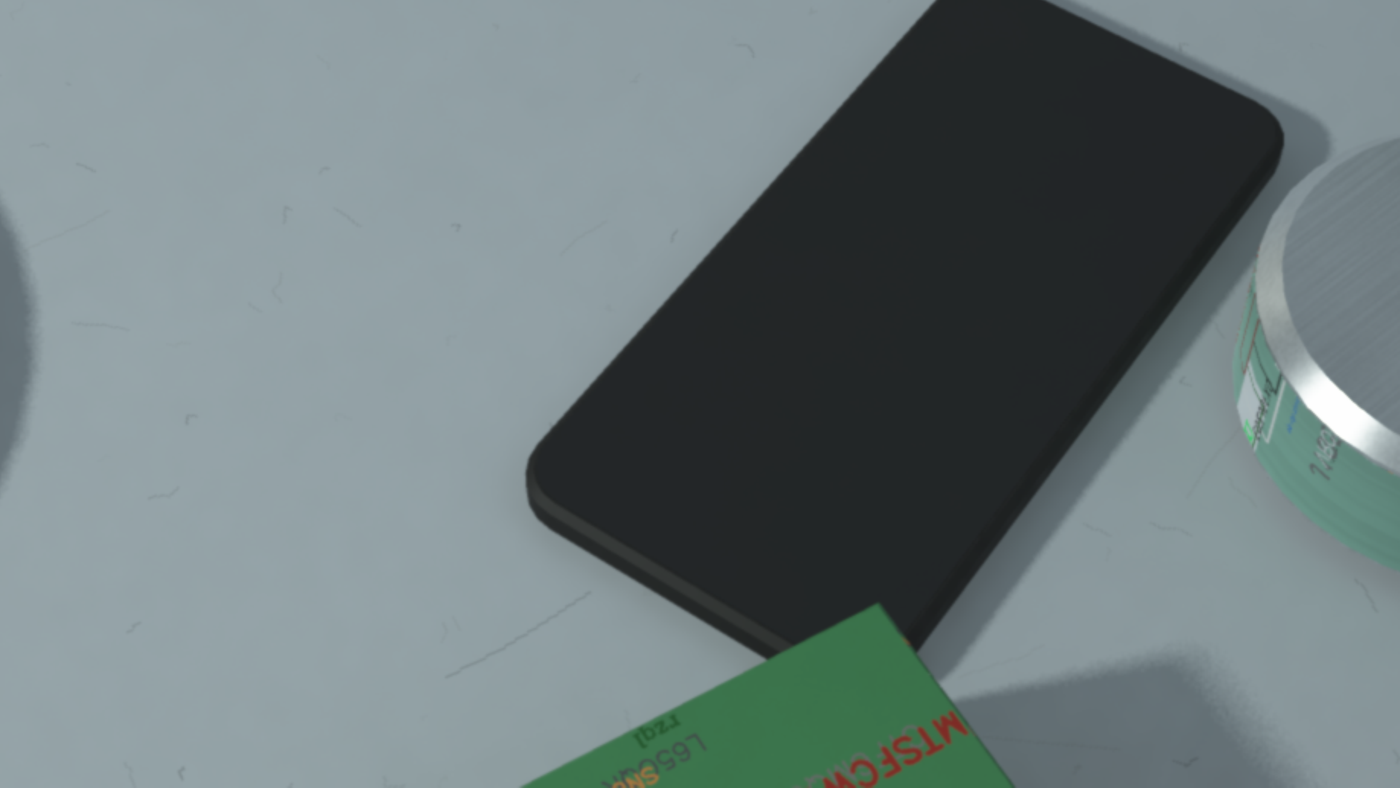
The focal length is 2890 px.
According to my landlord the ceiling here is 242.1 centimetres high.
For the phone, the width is 7.8 centimetres.
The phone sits 53.5 centimetres from the camera.
